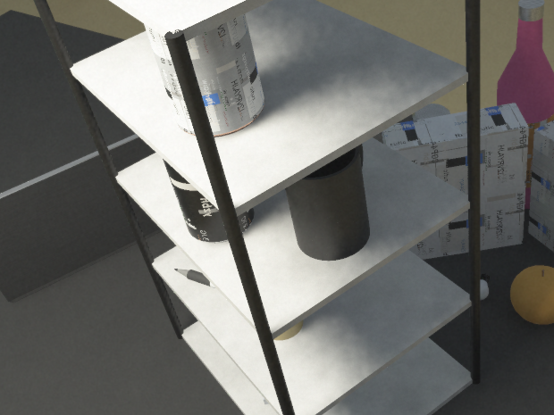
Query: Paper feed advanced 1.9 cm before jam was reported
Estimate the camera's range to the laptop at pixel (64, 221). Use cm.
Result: About 102 cm.
